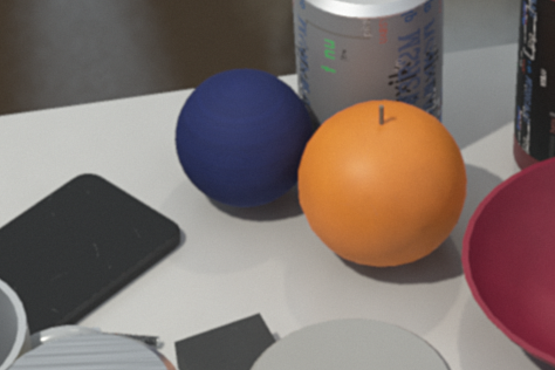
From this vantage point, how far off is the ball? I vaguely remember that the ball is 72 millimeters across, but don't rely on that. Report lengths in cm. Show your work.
Real size ≈ 6.4 cm
Edges: (178, 116), (302, 156)
Size in the image = √((302 - 178)² + (156 - 116)²) = 130 px
Focal length ≈ 1690 px
Depth = focal length · real size / size in the image = 1690 · 6.4 / 130 = 83.2 cm
